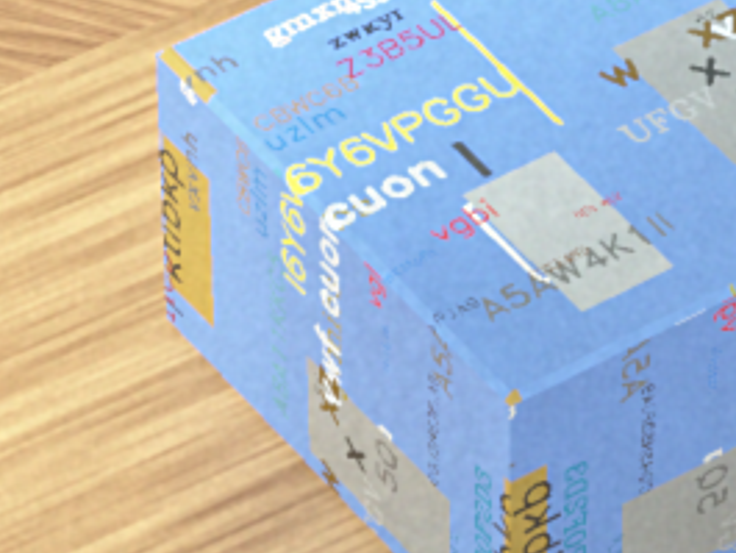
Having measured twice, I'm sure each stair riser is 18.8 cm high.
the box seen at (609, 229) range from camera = 69.4 cm
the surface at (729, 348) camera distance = 69.3 cm
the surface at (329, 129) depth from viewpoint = 70.4 cm
